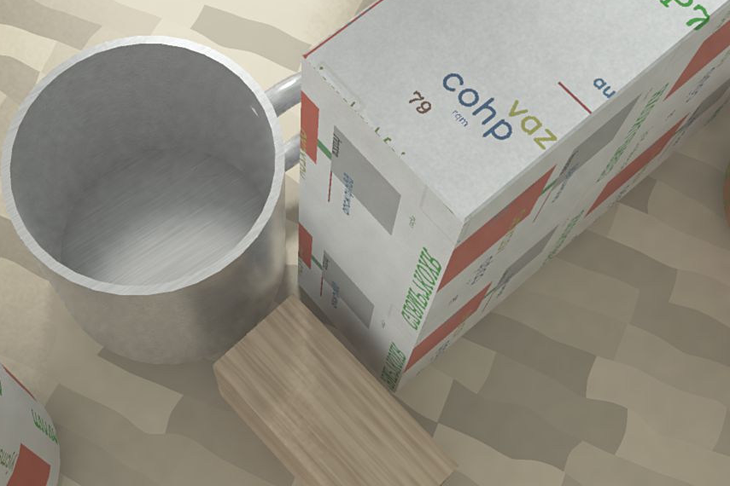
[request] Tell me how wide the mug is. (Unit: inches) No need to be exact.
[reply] That'd be about 4 inches.
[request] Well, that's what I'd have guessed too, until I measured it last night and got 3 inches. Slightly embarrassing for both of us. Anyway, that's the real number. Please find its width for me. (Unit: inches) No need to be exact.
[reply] 3 inches, going by the figure you gave.
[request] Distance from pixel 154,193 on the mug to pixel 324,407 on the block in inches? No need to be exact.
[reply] 4 inches
